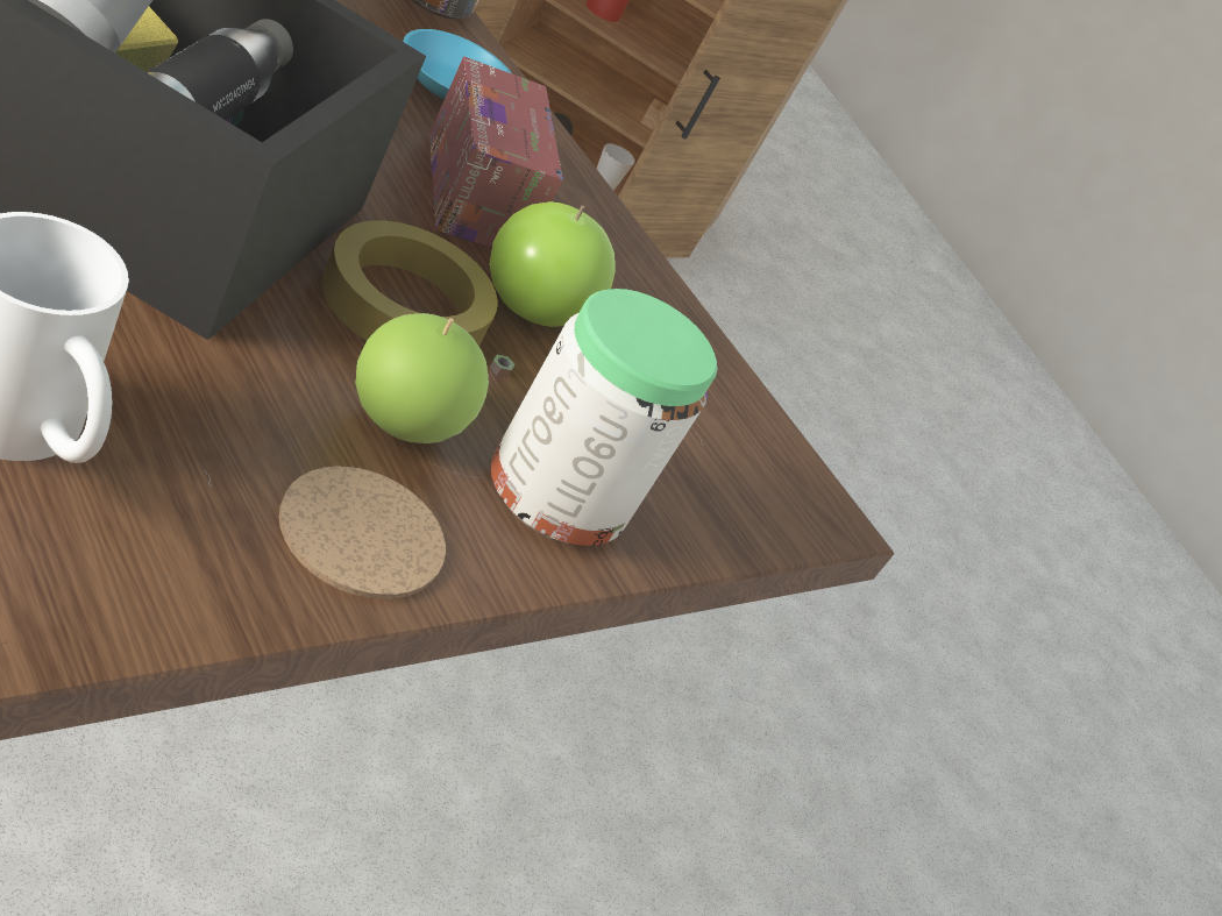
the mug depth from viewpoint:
658mm
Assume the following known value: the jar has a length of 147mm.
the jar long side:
147mm
